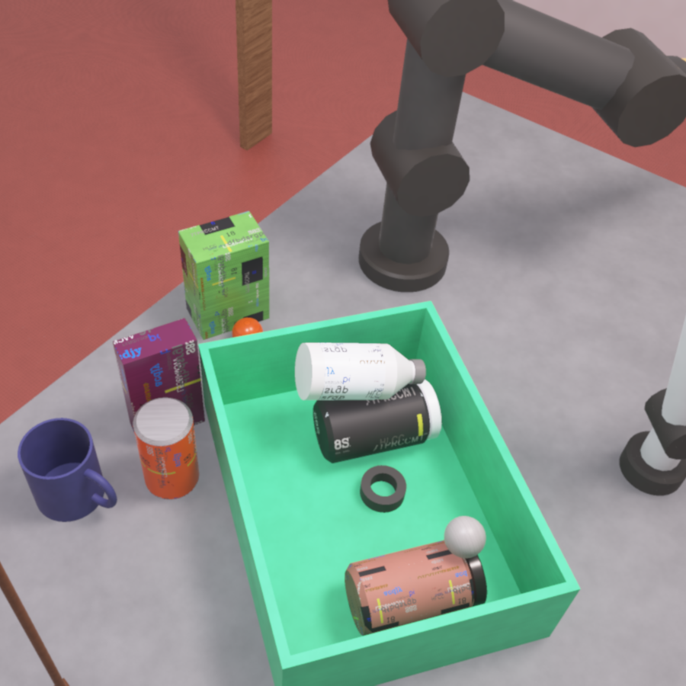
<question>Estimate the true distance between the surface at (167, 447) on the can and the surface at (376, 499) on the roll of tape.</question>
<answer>Approx. 25.5 centimeters.</answer>
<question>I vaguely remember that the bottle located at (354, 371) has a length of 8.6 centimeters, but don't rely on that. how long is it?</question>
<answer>Approx. 15.5 centimeters.</answer>
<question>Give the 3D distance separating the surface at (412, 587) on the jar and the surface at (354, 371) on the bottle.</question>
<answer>Approx. 24.2 centimeters.</answer>
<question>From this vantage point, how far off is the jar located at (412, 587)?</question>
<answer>Approx. 85.4 centimeters.</answer>
